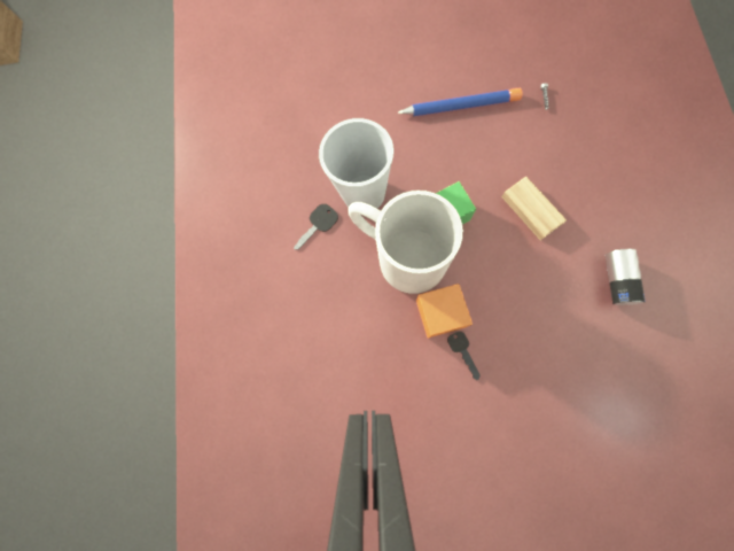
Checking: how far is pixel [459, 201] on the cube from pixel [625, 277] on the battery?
approx. 0.169 metres
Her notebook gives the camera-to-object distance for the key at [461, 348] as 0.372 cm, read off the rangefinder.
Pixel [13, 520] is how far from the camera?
approx. 1.116 metres
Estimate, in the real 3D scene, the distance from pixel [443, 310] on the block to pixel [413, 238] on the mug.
approx. 0.091 metres
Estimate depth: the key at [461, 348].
That 0.372 cm doesn't fit this picture. I'd estimate 0.372 metres.
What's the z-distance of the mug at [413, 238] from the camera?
approx. 0.399 metres
